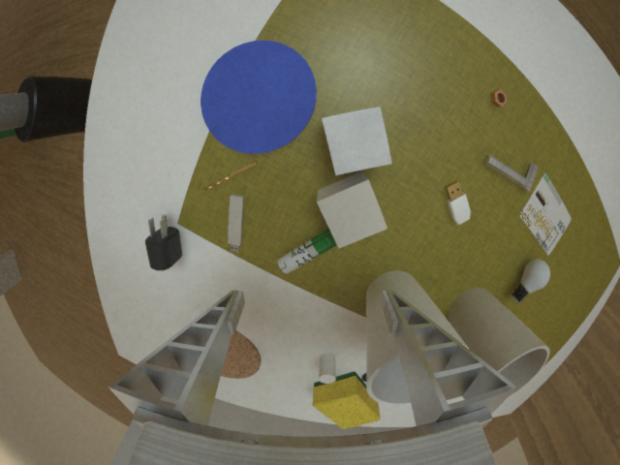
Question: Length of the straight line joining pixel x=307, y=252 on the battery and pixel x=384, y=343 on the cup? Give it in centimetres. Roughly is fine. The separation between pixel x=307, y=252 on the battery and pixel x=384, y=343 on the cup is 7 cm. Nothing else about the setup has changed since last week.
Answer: 7 cm

